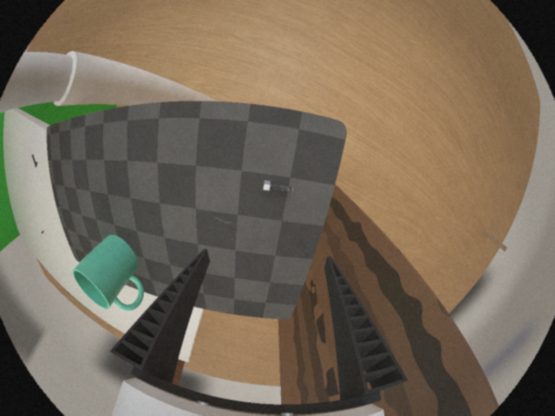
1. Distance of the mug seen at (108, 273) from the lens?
16.4 cm.
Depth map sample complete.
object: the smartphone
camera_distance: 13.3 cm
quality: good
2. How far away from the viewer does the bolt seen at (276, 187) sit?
18.3 cm.
